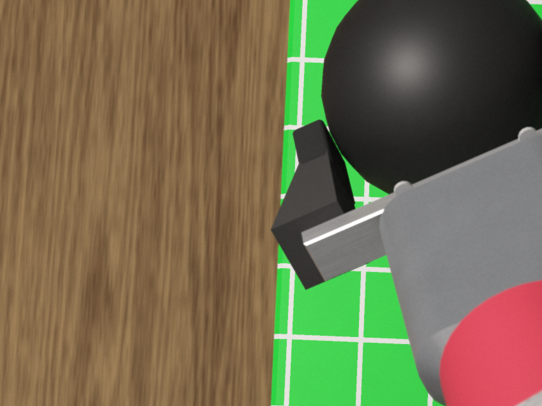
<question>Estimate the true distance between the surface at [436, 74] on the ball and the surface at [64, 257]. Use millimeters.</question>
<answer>1020mm</answer>
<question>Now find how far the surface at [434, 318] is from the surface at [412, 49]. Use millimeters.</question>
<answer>90mm</answer>
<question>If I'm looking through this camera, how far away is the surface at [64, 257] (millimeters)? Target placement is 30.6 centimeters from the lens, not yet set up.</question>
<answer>1417mm</answer>
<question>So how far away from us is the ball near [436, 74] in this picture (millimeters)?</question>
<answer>424mm</answer>
